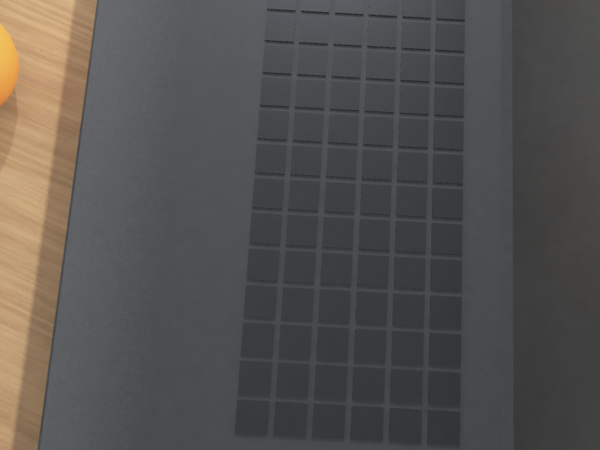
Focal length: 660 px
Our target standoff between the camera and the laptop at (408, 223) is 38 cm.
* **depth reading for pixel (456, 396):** 33 cm
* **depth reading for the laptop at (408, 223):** 34 cm
